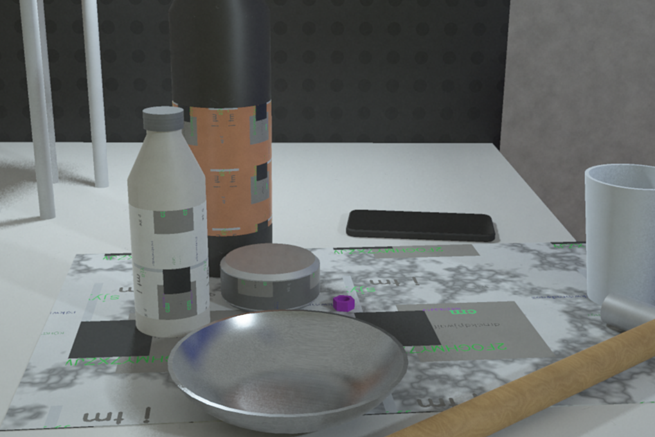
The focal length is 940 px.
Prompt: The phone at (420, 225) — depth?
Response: roughly 974 mm

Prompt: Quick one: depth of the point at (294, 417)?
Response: roughly 546 mm

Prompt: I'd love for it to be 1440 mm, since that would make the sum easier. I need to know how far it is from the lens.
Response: roughly 546 mm

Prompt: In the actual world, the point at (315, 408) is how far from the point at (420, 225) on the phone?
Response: roughly 392 mm

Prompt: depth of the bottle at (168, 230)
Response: roughly 700 mm

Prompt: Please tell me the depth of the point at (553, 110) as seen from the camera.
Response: roughly 3401 mm

